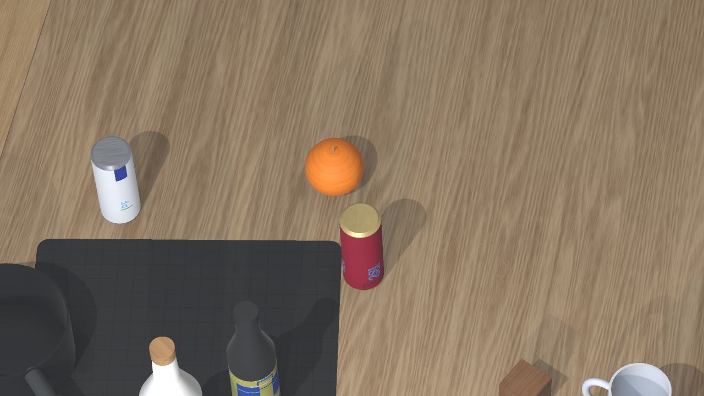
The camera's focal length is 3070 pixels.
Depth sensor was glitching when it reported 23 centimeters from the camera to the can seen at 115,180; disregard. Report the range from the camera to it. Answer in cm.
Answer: 395 centimeters.
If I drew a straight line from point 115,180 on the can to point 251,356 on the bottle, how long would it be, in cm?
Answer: 36 centimeters.
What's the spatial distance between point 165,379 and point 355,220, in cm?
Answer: 39 centimeters.
